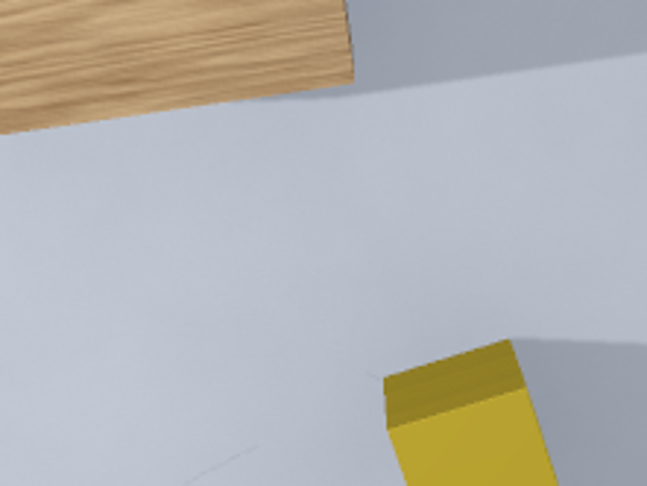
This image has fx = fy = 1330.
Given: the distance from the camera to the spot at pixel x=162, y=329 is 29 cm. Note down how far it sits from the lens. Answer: 29 cm.
